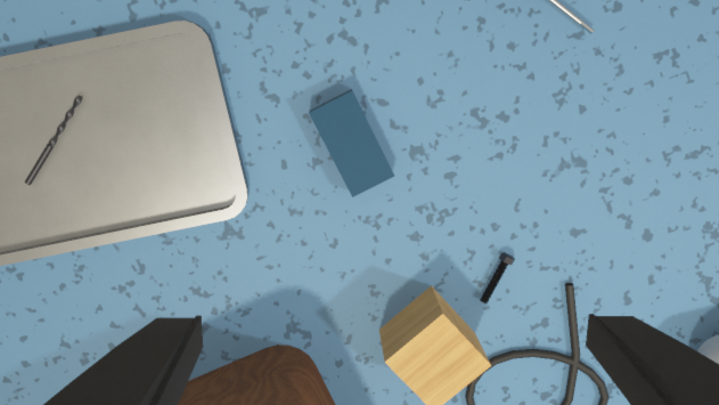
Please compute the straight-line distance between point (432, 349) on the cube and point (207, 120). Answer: 20.4 centimeters
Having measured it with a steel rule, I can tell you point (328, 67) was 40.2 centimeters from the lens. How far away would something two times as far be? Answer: 80.4 centimeters
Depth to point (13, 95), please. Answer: 39.5 centimeters
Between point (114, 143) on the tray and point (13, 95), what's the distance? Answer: 6.4 centimeters
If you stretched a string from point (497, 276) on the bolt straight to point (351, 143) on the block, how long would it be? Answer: 13.2 centimeters
